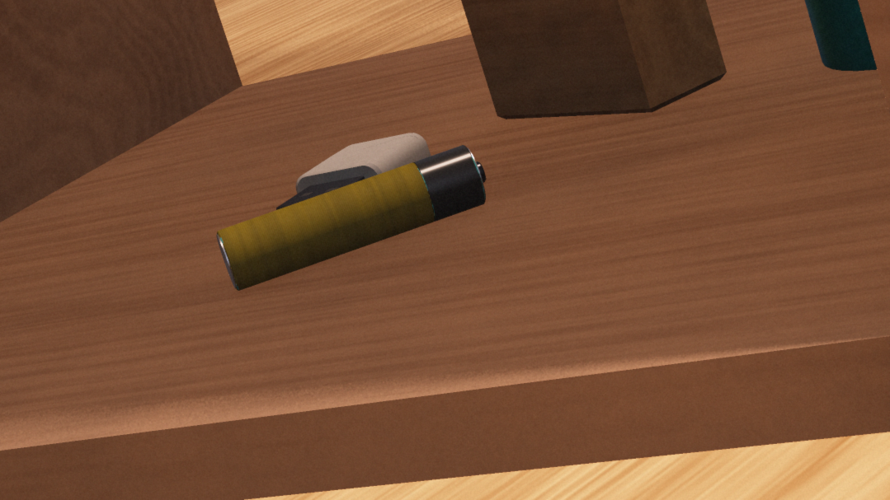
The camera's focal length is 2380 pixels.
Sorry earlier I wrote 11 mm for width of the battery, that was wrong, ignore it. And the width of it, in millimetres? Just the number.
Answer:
10
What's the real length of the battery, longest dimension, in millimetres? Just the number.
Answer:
45
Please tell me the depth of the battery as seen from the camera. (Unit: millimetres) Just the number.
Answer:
389
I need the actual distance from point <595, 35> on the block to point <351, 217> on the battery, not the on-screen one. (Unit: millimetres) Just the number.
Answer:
67
